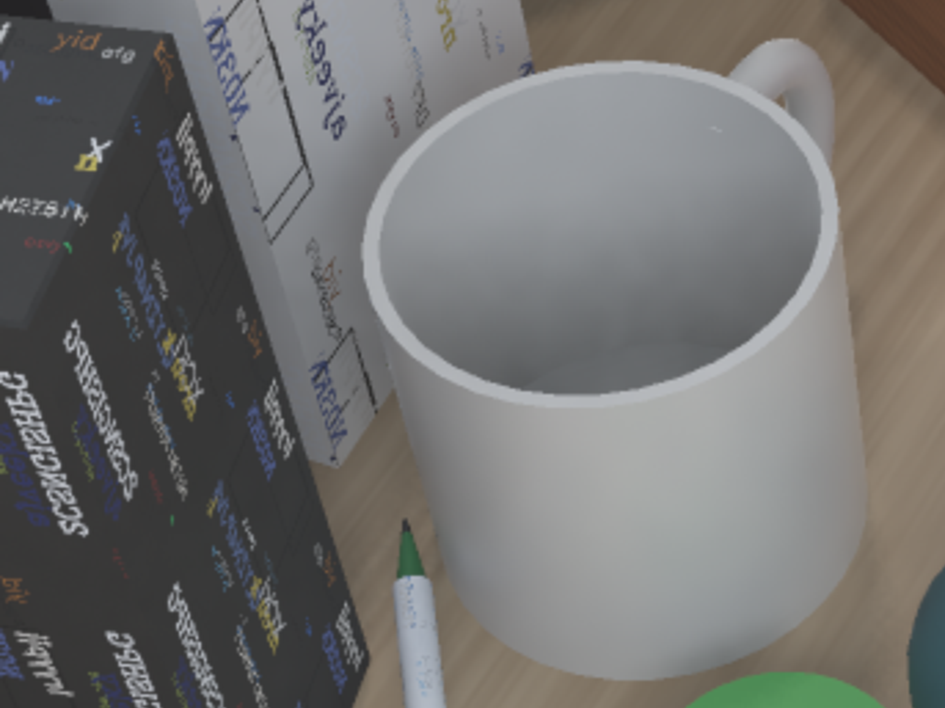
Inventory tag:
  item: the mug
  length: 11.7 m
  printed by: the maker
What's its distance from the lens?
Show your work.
11.7 m can't be right, so I'll go by the picture.
Physical span ≈ 11.7 cm
Endpoints: (583, 64), (661, 676)
Span in pixels = sqrt((661 - 583)^2 + (676 - 64)^2) = 617 px
Focal length ≈ 3250 px
Distance = focal length * physical span / span in pixels = 3250 * 11.7 / 617 = 61.6 cm
